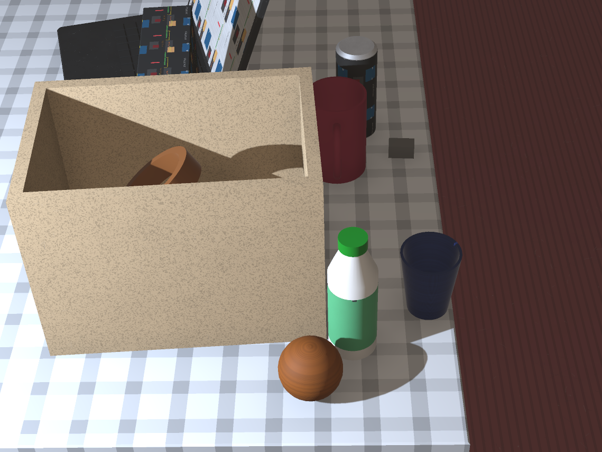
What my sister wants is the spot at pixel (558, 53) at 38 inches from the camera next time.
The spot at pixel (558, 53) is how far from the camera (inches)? 104.2
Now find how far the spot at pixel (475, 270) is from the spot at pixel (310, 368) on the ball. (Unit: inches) 43.4
